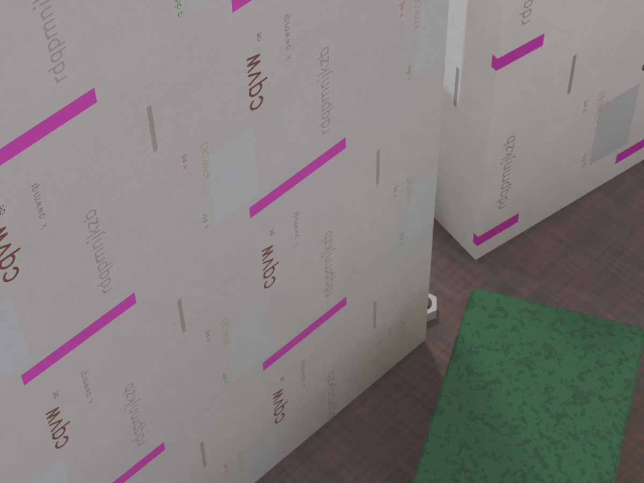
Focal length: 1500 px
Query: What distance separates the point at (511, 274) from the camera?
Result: That's 54 centimeters.
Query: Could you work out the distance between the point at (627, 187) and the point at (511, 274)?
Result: ~6 centimeters
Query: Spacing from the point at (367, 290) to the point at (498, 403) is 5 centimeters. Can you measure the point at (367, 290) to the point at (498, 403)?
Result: From what you told me, 5 centimeters.
